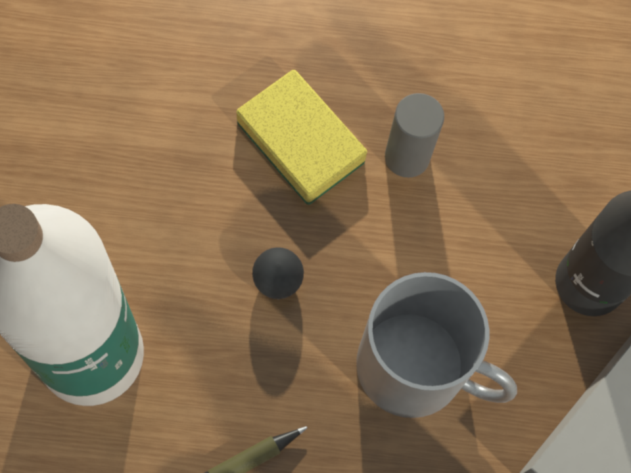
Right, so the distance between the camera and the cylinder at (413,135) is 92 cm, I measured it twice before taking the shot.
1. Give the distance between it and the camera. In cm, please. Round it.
92
